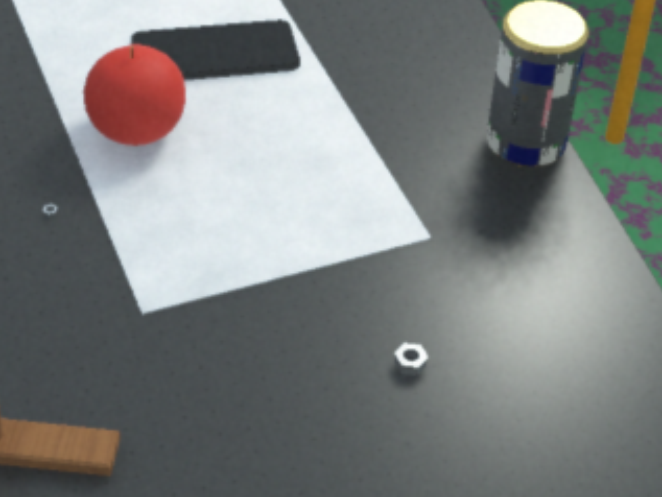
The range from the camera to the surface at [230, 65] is 123.7 cm.
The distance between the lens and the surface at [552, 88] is 111.2 cm.
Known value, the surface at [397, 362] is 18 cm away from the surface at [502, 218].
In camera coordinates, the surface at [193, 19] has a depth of 131.5 cm.
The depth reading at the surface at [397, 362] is 102.9 cm.
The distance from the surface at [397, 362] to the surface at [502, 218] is 18 cm.
